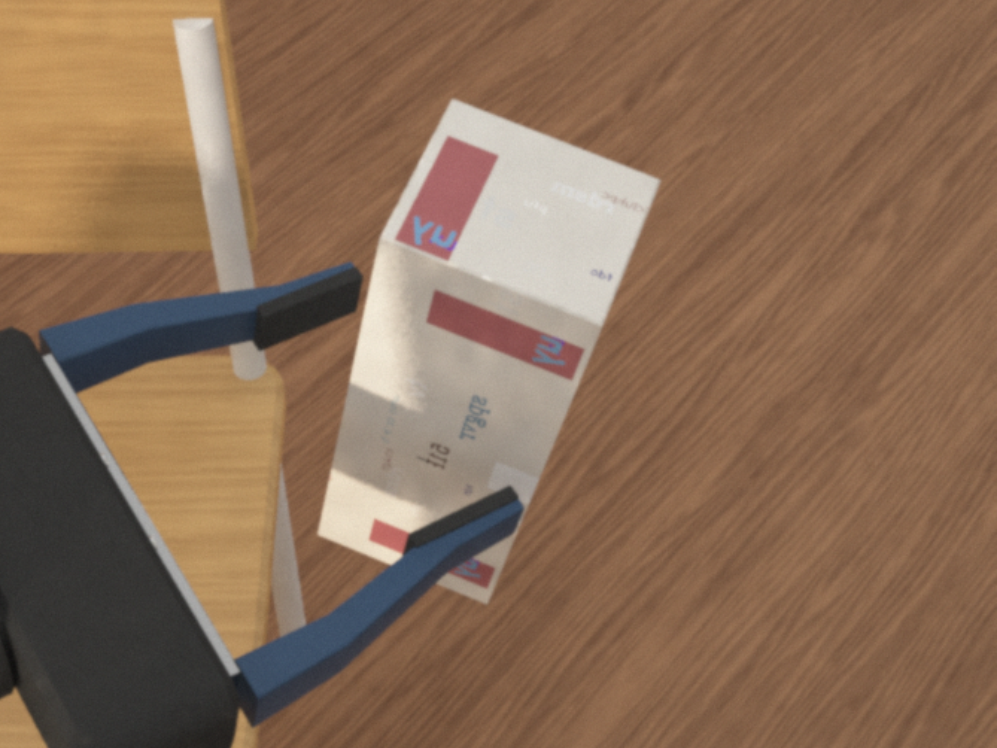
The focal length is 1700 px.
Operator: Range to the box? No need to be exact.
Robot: 53 cm
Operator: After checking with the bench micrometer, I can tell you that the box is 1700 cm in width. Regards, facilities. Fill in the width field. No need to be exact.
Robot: I think there's been a mix-up: it looks like 7 cm, not 1700 cm.
